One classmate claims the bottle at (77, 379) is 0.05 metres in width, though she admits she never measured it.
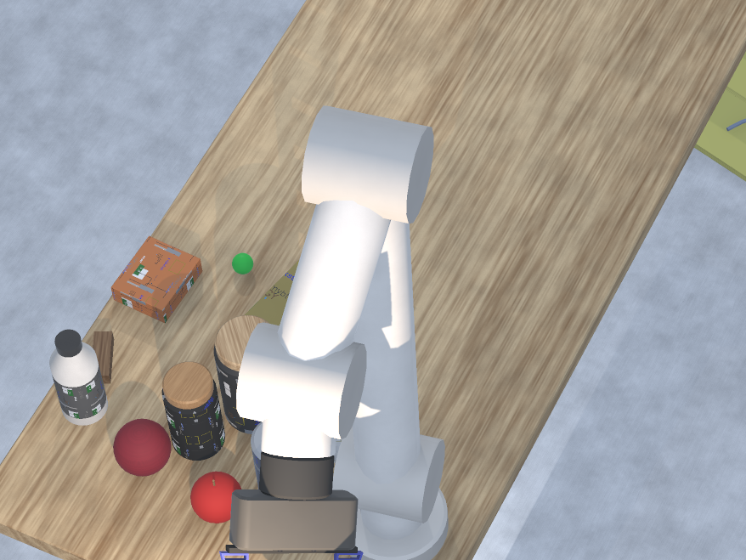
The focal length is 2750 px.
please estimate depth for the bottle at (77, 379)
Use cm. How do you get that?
Real size ≈ 5.3 cm
Opposite edges: (54, 382), (100, 371)
Size in the image = √((100 − 54)² + (382 − 371)²) = 47 px
Depth = focal length × real size ÷ size in the image = 2750 × 5.3 ÷ 47 = 310.1 cm
